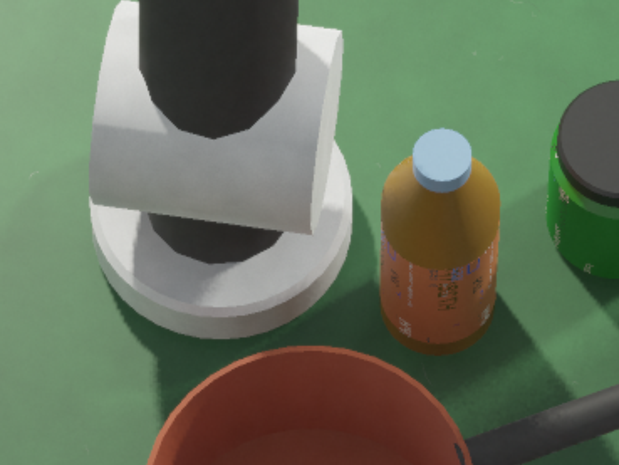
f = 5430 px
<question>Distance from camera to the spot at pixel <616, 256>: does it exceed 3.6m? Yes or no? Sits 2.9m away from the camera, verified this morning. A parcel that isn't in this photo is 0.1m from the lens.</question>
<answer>no</answer>
